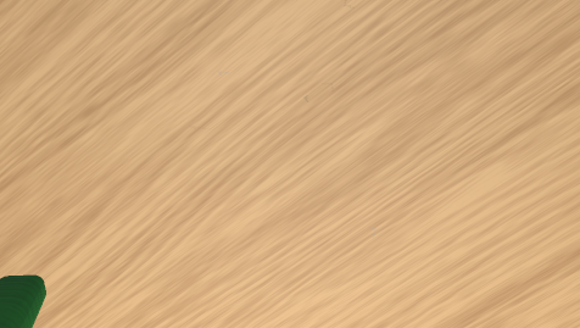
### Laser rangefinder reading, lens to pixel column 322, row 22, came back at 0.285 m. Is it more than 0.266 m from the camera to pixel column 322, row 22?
yes

